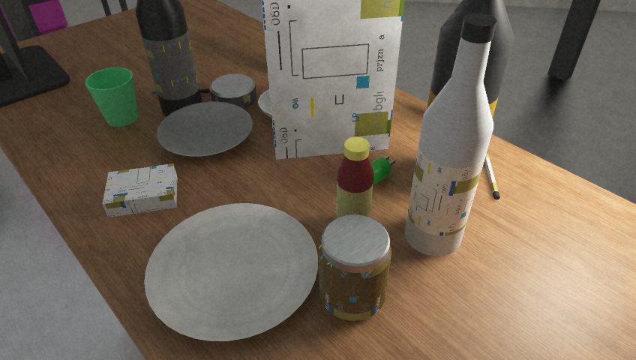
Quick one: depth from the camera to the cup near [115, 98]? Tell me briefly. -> About 80.2 cm from the camera.
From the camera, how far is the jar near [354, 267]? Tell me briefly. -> 48.2 cm, roughly.
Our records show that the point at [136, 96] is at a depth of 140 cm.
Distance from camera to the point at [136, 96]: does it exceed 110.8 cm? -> Yes
